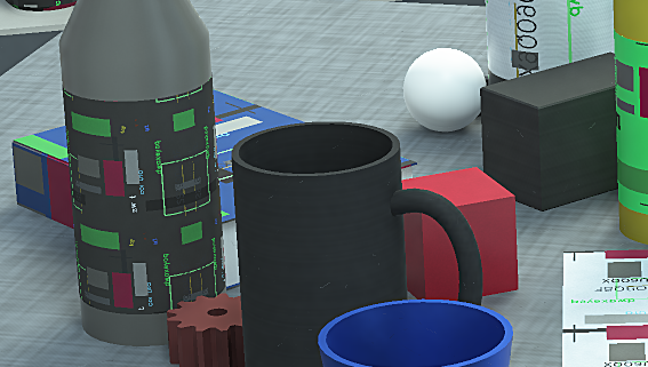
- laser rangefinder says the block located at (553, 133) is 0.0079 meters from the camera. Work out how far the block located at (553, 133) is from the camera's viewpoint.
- About 1.64 meters, going by the photo. Is 0.0079 meters a typo?
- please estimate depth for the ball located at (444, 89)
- about 1.74 meters
